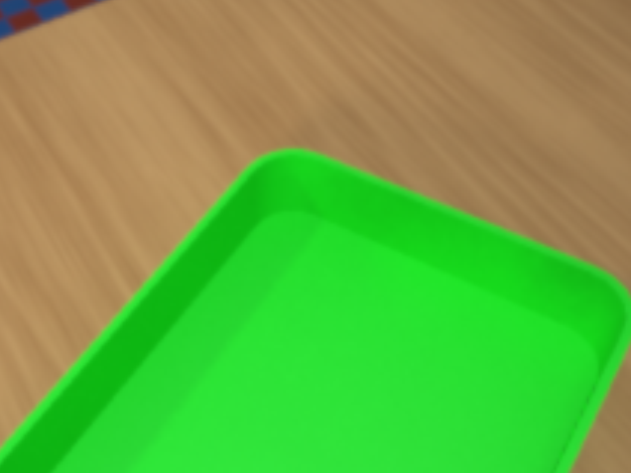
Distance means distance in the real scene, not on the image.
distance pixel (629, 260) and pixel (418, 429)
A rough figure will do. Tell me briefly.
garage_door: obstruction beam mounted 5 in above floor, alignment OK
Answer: Roughly 4 in in a straight line.
